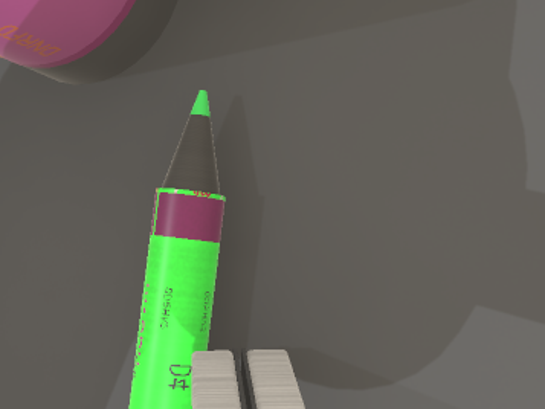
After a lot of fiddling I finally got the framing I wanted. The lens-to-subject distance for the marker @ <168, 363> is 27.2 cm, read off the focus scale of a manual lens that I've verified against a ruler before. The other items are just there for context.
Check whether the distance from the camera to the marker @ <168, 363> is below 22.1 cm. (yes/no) No.
